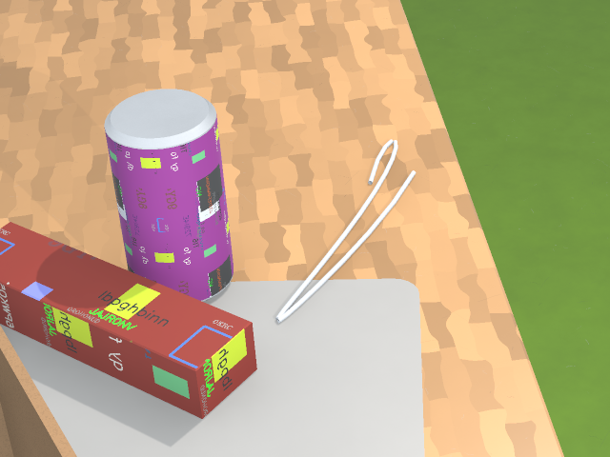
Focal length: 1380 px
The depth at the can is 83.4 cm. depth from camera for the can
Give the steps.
Depth ≈ 83.4 cm (given)
No estimate is needed, so the answer is 83.4 cm.
